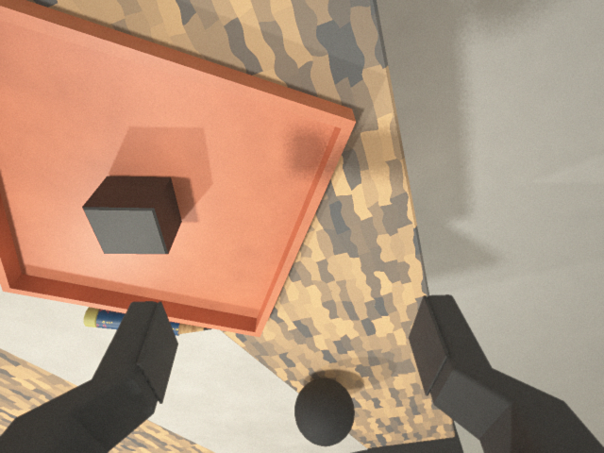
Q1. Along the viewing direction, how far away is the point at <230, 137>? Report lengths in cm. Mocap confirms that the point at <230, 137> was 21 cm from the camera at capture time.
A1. 21 cm

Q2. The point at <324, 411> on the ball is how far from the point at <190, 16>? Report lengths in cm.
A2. approx. 35.4 cm

